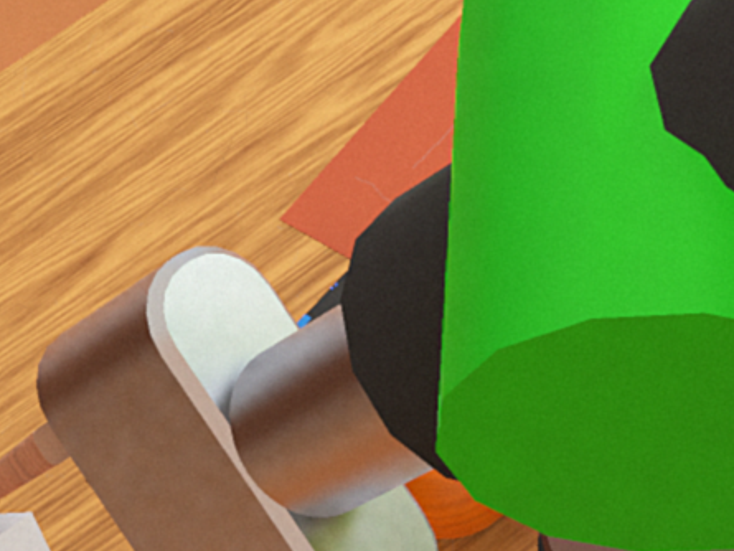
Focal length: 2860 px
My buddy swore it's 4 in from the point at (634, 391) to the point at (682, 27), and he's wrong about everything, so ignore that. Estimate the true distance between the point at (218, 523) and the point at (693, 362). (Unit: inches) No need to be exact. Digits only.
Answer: 8
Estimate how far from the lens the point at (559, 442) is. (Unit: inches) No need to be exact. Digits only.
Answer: 22
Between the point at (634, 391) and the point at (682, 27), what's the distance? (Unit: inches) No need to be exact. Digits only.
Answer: 3
